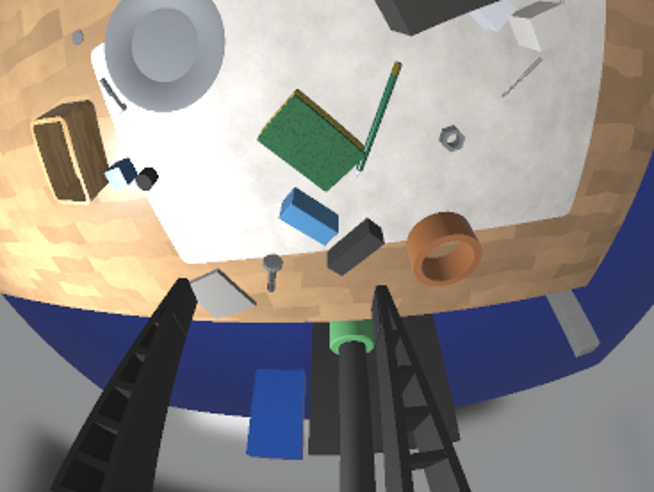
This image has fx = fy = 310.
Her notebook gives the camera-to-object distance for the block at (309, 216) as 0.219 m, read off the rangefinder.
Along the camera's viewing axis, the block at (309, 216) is 0.219 m out.
